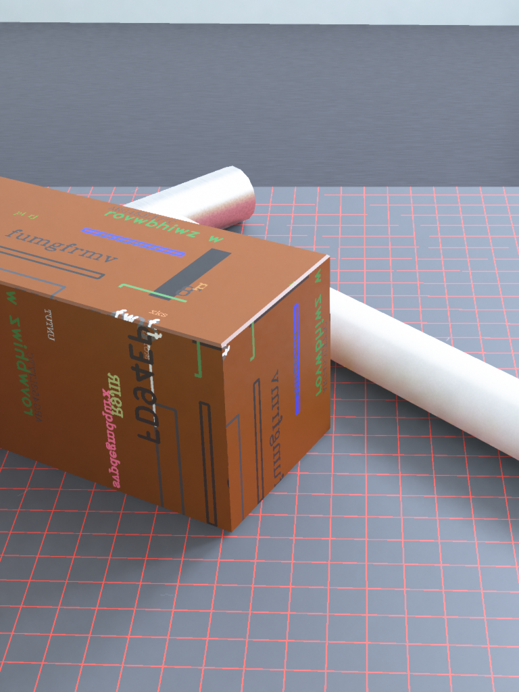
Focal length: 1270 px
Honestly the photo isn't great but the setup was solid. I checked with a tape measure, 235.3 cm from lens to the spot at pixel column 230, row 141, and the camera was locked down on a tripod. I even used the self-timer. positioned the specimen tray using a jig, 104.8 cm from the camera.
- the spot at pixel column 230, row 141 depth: 235.3 cm.
